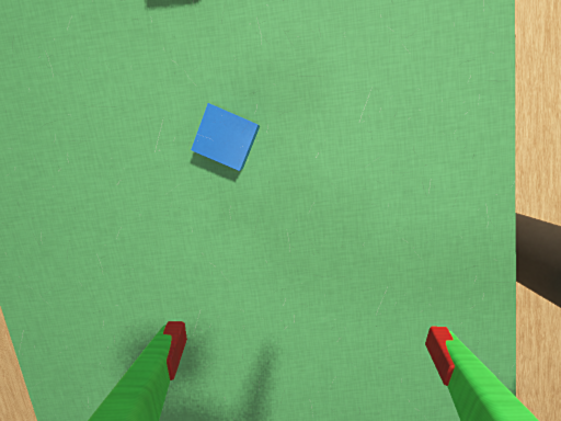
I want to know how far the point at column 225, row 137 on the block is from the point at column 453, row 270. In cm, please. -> 27.9 cm.
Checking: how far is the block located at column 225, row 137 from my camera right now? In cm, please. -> 31.6 cm.
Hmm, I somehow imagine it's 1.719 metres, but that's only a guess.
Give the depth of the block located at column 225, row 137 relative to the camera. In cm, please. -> 31.6 cm.
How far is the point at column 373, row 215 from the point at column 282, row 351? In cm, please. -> 18.7 cm.
